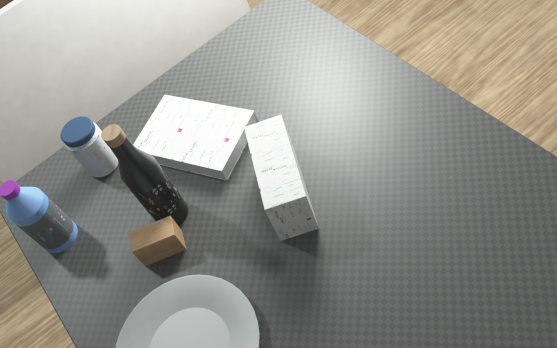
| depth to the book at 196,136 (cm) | 110.2 |
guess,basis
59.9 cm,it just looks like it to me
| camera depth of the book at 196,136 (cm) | 110.2 |
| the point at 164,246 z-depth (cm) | 98.1 |
